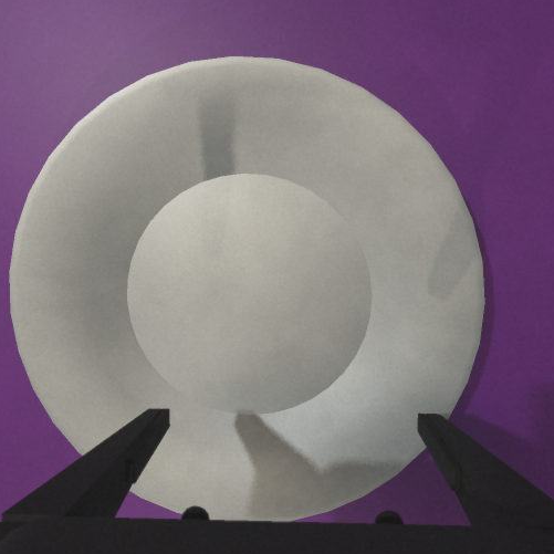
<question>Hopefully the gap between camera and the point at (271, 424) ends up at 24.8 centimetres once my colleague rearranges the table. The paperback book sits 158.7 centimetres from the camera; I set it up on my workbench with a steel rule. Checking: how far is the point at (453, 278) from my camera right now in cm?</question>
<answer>roughly 16.2 centimetres</answer>
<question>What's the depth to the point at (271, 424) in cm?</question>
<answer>roughly 18.7 centimetres</answer>
